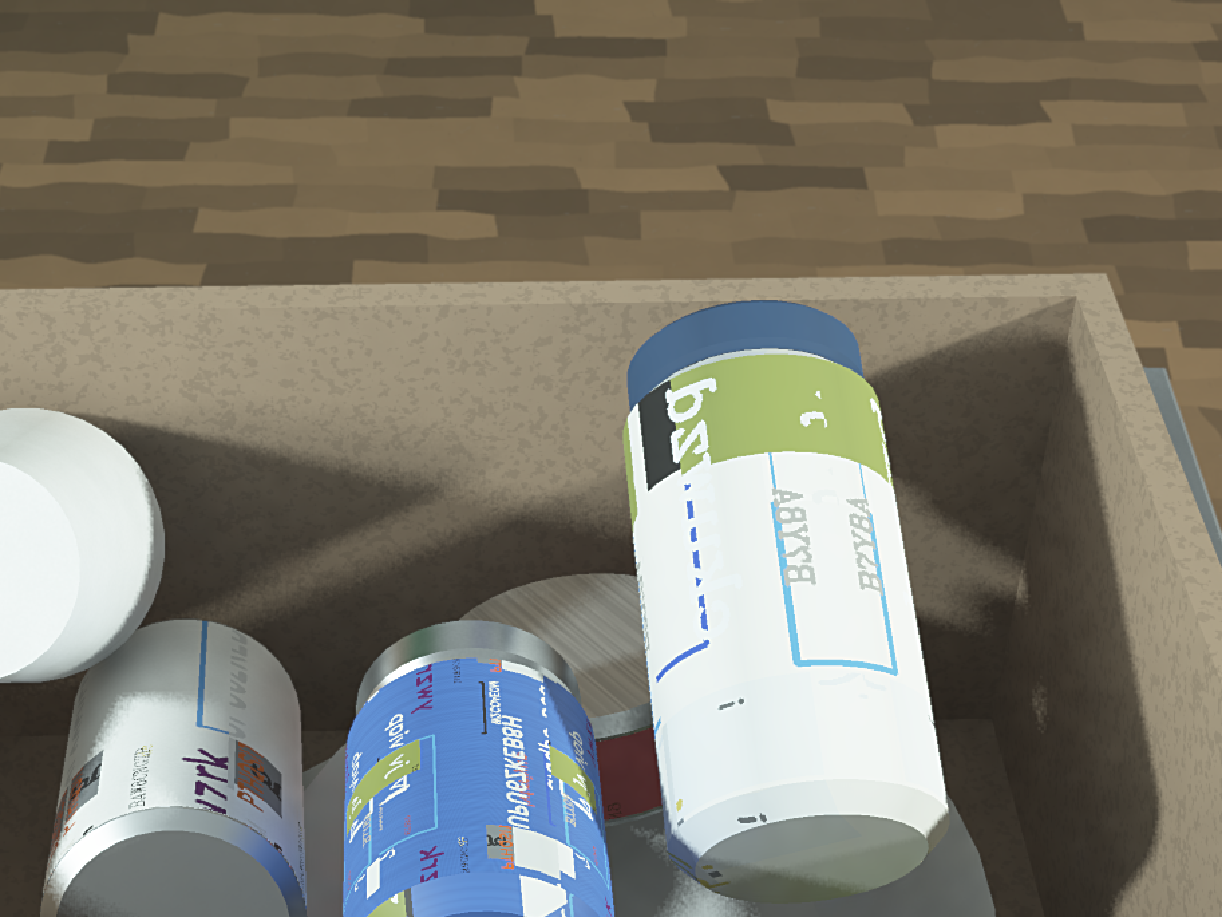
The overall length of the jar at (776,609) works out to 15 centimeters.
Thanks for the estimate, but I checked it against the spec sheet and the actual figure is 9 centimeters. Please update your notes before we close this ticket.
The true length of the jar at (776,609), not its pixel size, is 9 centimeters.
